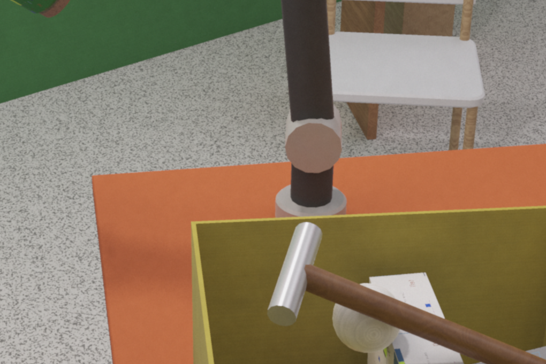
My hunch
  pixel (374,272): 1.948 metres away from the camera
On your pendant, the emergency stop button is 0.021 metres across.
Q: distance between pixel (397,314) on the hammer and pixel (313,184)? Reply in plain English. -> Measured point to point, pixel (397,314) on the hammer and pixel (313,184) are 0.537 metres apart.
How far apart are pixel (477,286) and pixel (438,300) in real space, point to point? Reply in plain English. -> In the real scene, pixel (477,286) and pixel (438,300) are separated by 0.045 metres, point to point.
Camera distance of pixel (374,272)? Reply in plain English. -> Pixel (374,272) sits 1.324 metres from the camera.
